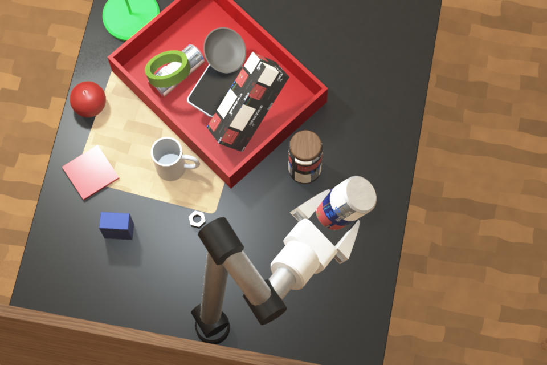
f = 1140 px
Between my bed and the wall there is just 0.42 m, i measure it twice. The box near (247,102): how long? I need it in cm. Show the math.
Depth ≈ 246.5 cm
Endpoints: (222, 144), (273, 60)
Size in pixels = √((273 - 222)² + (144 - 60)²) = 98 px
Real size = depth · size in pixels / focal length = 246.5 · 98 / 1140 = 21.2 cm
